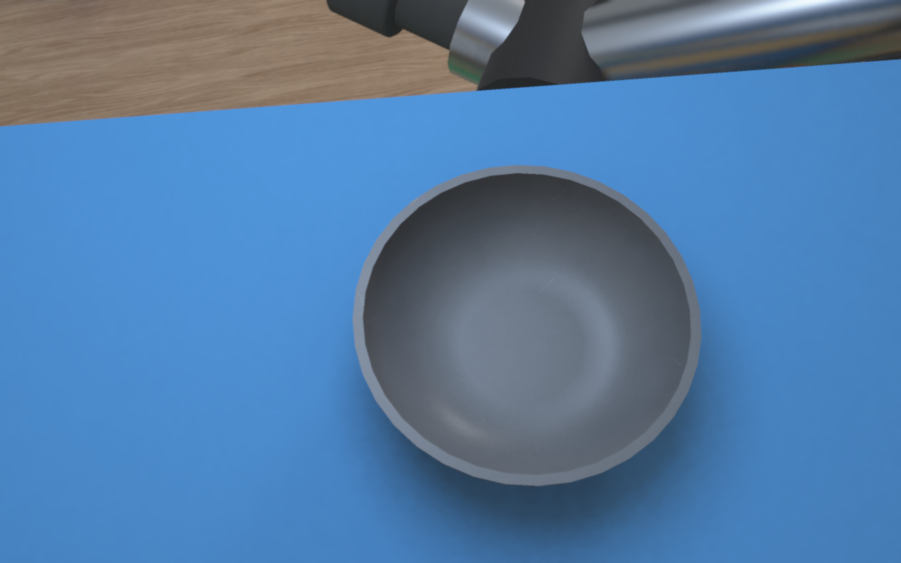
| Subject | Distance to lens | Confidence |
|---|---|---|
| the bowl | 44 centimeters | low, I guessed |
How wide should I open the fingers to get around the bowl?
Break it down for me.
Depth ≈ 28.9 cm
Edge pixels: (361, 368), (693, 282)
Size in the image = sqrt((693 - 361)^2 + (368 - 282)^2) = 343 px
Focal length ≈ 990 px
Actual size = depth * size in the image / focal length = 28.9 * 343 / 990 = 10.0 cm
